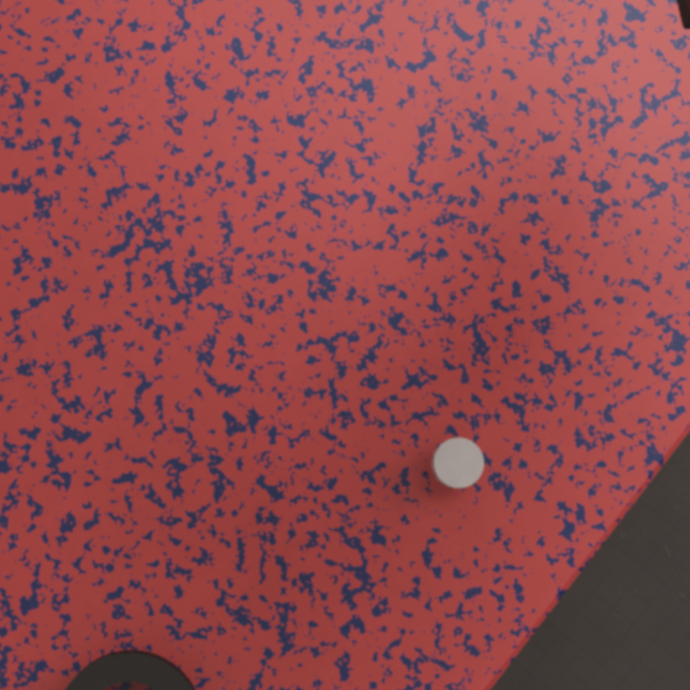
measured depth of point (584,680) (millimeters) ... 1597
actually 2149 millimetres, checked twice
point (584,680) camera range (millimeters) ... 2149
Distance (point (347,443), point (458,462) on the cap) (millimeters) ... 56
